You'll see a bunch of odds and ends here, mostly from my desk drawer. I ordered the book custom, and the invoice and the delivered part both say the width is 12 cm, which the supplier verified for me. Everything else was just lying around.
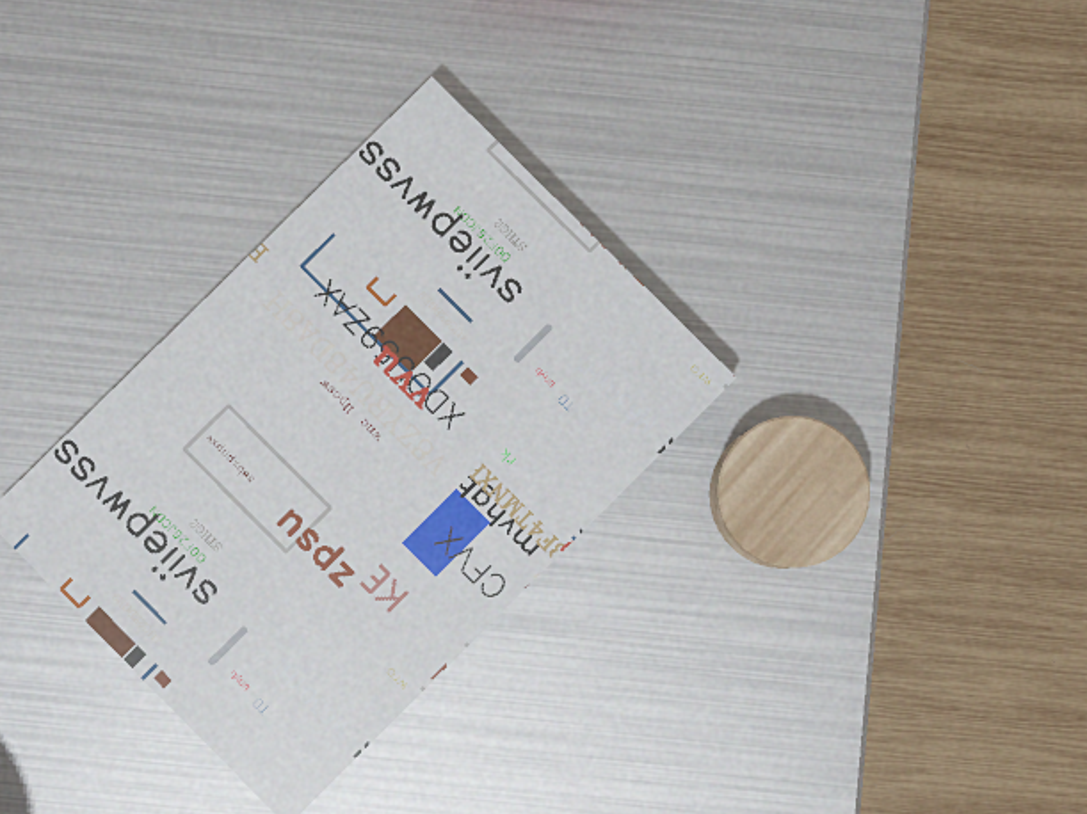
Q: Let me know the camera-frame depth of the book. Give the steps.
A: True size = 12.0 cm (as stated)
Edge pixels: (206, 297), (511, 601)
Apparent size = √((511 - 206)² + (601 - 297)²) = 431 px
Focal length ≈ 1740 px
Depth = focal length · true size / apparent size = 1740 · 12.0 / 431 = 48.4 cm
